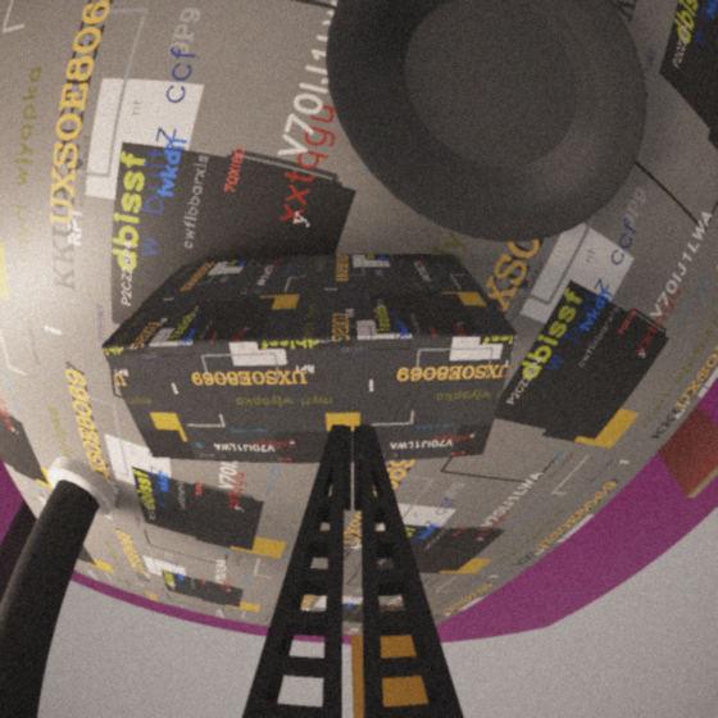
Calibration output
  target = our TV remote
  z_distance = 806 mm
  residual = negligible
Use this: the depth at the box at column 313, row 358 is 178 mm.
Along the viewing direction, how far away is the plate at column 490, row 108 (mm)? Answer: 210 mm
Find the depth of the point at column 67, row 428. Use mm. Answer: 387 mm
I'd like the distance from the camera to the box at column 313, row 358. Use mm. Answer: 178 mm
